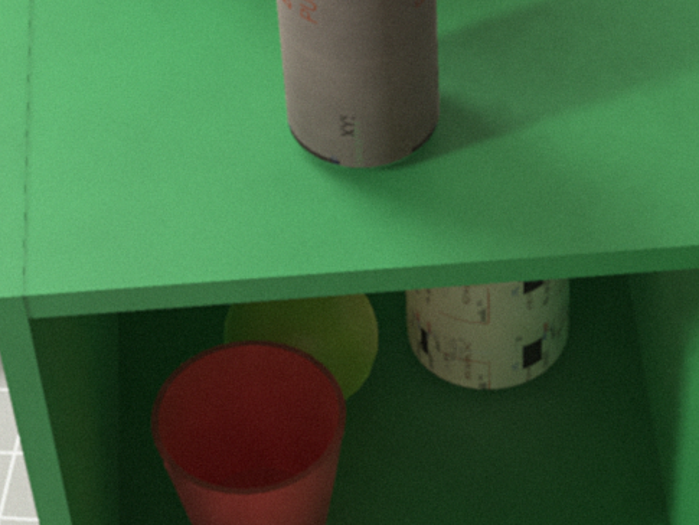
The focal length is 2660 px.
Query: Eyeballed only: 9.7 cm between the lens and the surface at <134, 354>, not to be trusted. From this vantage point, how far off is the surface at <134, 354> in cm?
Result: 124.3
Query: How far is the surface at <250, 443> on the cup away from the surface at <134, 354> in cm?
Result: 9.2
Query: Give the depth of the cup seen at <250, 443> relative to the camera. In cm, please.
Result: 118.2
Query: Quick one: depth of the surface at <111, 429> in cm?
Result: 117.8
